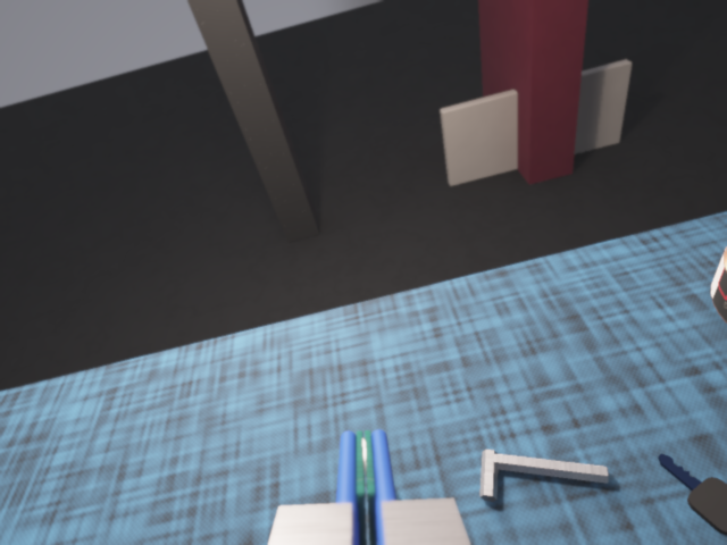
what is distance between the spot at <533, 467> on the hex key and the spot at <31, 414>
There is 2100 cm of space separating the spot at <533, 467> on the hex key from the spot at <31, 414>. 2100 cm can't be right. It looks like about 33.8 cm.
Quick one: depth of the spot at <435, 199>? about 172.4 cm
